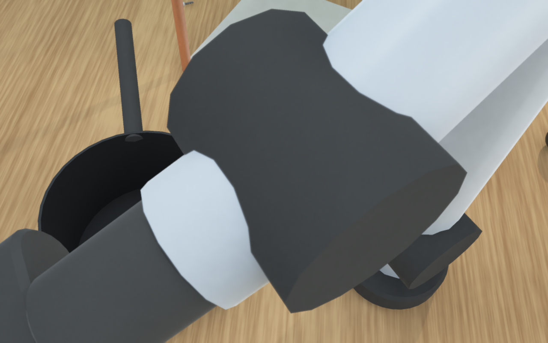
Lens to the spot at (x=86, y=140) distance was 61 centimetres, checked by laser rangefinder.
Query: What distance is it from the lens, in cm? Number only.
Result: 61
